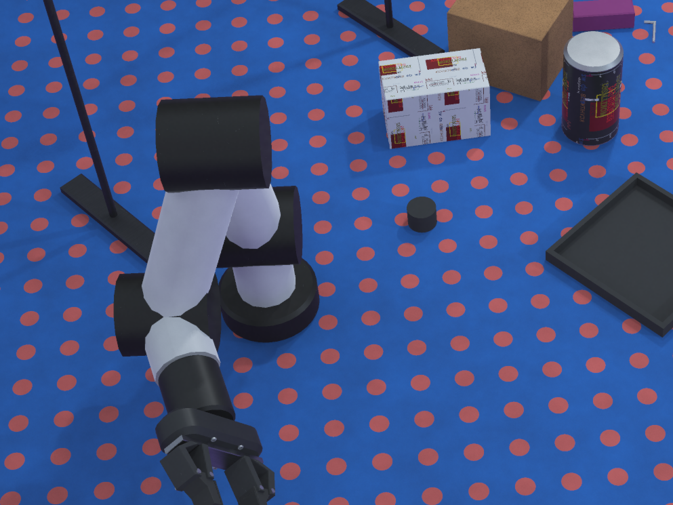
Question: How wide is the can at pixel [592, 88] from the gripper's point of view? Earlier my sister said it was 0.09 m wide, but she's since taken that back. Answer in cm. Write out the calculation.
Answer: Depth: about 168.5 cm
Endpoints: (563, 87), (621, 89)
Size in the image = sqrt((621 - 563)^2 + (89 - 87)^2) = 58 px
Focal length: about 1520 px
Physical size = depth * size in the image / focal length = 168.5 * 58 / 1520 = 6.4 cm
